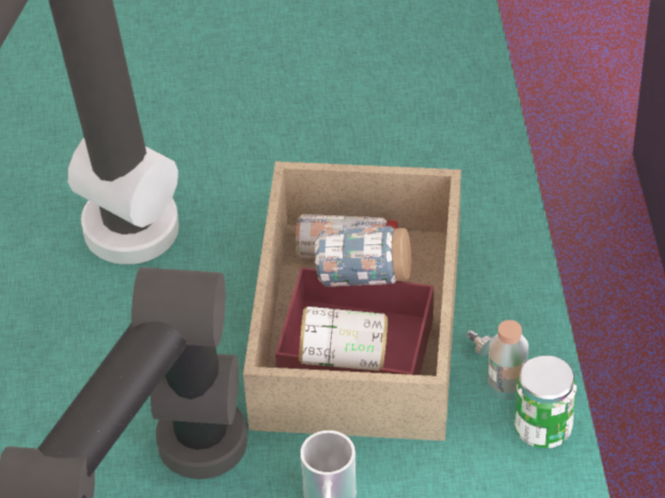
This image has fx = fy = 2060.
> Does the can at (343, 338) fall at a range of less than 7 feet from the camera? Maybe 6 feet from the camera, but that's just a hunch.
No.
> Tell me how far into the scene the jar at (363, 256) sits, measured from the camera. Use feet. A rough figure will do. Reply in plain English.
Measured from the camera, the jar at (363, 256) is 9 feet away.
